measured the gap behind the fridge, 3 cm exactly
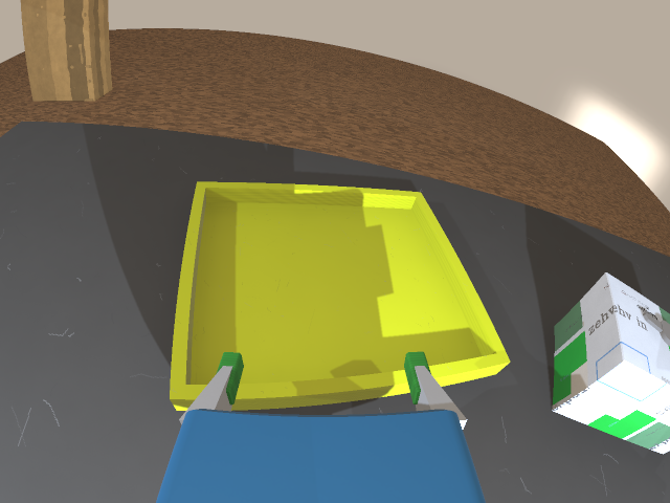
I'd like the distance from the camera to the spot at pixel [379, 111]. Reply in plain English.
About 232.2 cm.

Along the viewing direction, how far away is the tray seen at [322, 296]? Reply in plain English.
The tray seen at [322, 296] sits about 21.4 cm away.

